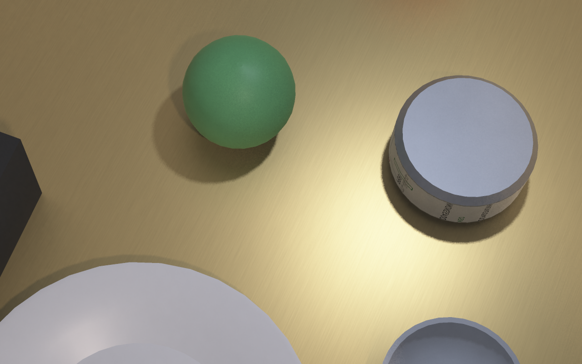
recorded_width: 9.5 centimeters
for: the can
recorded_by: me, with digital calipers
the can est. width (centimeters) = 9.5
